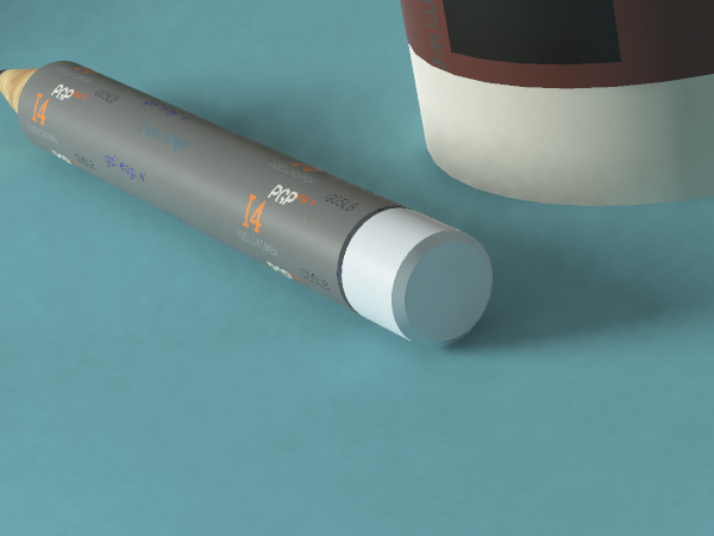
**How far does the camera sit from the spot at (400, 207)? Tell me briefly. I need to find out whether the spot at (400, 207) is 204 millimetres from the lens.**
Roughly 262 millimetres.

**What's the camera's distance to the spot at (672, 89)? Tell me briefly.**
275 millimetres, roughly.

